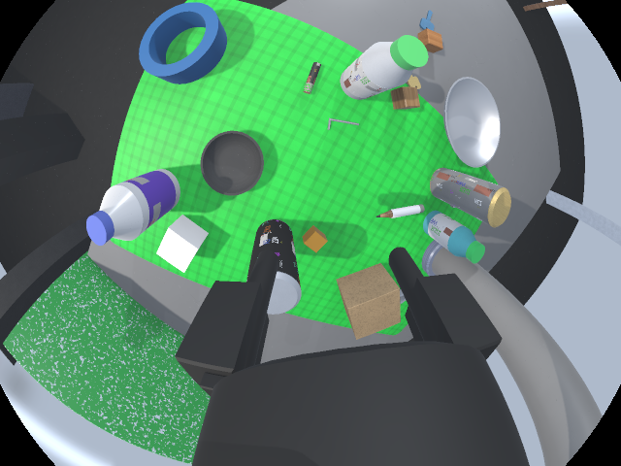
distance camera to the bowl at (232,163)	25.5 centimetres.
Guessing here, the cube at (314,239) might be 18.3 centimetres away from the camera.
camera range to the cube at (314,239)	29.4 centimetres.
